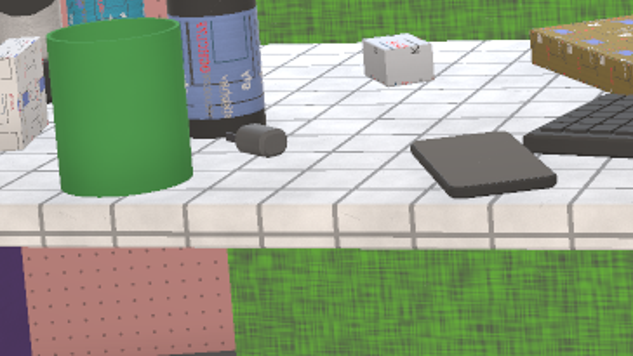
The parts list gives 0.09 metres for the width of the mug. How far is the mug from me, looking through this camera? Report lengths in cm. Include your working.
Physical size ≈ 9.0 cm, as given
Opposite edges: (54, 113), (184, 101)
Size in the image = √((184 - 54)² + (113 - 101)²) = 131 px
Focal length ≈ 2240 px
Distance from the camera = focal length · physical size / size in the image = 2240 · 9.0 / 131 = 153.9 cm
